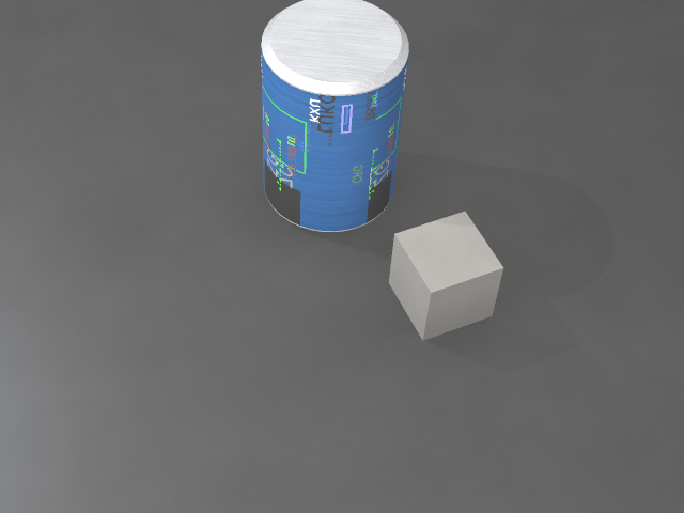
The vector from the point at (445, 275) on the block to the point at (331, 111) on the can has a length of 3.8 in.
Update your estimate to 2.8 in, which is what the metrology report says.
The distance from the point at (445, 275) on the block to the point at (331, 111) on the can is 2.8 in.
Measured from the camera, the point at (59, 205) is 18.2 in away.
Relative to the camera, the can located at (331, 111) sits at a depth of 15.9 in.
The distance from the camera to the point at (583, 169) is 19.2 in.
